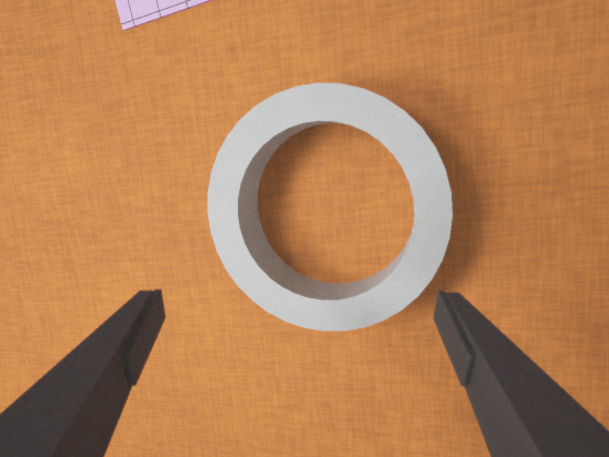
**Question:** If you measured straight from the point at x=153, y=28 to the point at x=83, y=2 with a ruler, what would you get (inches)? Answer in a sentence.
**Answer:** Measured in 3D, the distance from the point at x=153, y=28 to the point at x=83, y=2 is 1.6 inches.

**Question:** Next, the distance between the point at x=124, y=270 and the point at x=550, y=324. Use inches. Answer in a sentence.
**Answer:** The 3D distance between the point at x=124, y=270 and the point at x=550, y=324 comes to 8.5 inches.

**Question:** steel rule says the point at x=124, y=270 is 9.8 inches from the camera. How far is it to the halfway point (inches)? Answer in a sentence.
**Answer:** That comes to 4.9 inches.

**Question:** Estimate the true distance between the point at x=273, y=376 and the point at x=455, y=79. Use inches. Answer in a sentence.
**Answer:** Going straight from the point at x=273, y=376 to the point at x=455, y=79 covers 6.6 inches.

